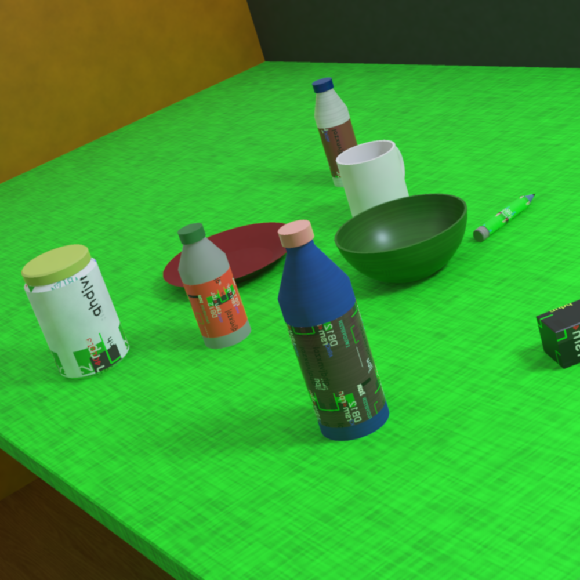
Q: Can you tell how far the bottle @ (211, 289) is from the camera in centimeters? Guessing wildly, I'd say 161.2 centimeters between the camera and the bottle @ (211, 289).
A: It's 133.2 centimetres away.
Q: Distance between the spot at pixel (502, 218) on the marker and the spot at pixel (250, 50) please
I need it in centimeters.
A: About 136.6 centimetres, straight-line.
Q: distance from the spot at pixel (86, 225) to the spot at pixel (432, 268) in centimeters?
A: ~79.5 centimetres
